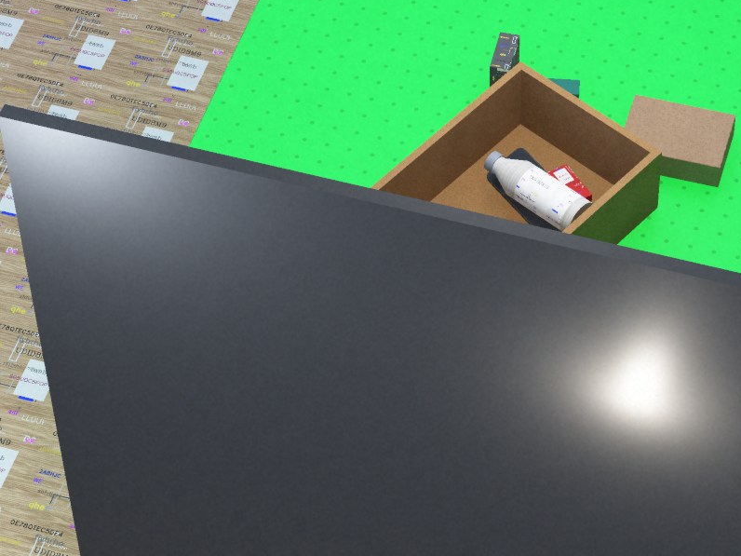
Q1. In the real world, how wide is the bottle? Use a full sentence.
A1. Width-wise, the bottle comes in at 0.05 meters.

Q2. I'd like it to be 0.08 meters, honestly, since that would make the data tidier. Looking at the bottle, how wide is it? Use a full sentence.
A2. Width-wise, the bottle comes in at 0.05 meters.

